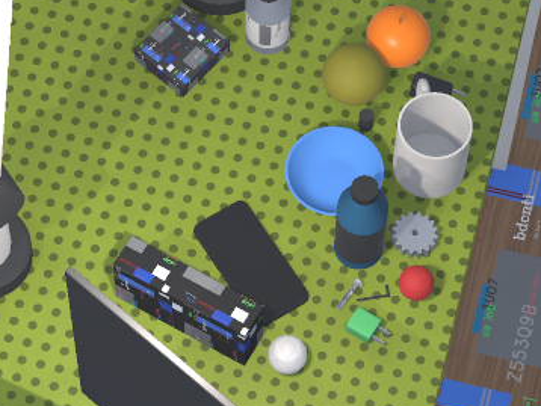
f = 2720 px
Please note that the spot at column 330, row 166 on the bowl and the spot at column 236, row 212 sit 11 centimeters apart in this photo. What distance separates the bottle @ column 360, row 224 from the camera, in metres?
2.66m
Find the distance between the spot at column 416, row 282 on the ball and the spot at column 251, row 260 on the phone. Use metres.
0.17m
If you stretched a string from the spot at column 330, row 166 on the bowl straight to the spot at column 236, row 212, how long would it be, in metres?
0.11m
